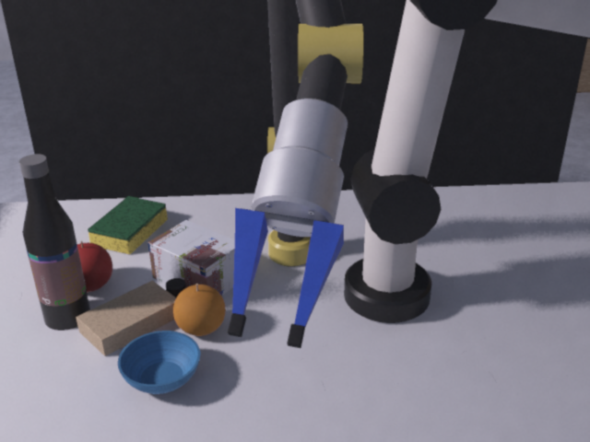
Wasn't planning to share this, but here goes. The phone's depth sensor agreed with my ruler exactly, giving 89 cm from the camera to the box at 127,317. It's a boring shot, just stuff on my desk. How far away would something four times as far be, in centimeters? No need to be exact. 356
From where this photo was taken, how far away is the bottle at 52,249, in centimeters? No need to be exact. 85
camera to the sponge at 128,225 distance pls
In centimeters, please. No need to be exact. 108
